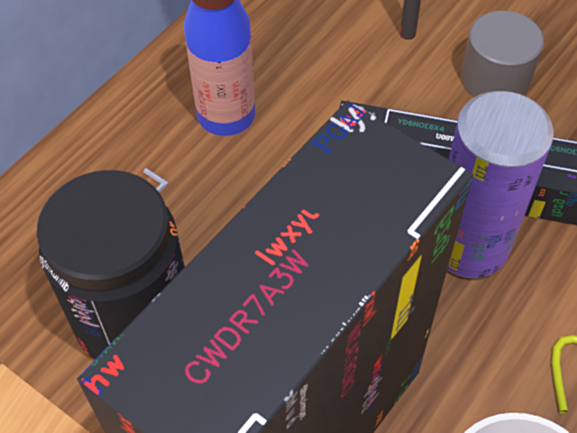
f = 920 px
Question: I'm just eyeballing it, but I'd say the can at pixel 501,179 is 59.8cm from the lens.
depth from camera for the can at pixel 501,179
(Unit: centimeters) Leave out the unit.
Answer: 50.6

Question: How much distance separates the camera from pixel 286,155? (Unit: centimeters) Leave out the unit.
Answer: 66.2

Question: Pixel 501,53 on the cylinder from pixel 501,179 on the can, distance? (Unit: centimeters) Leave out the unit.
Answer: 17.8

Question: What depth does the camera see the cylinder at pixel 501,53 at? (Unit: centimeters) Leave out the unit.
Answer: 65.2

